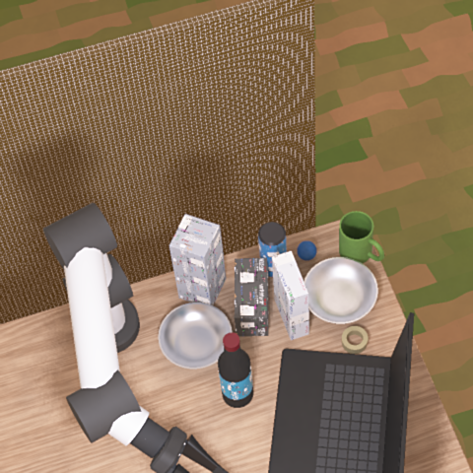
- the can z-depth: 275 cm
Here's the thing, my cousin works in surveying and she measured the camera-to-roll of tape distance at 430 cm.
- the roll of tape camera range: 430 cm
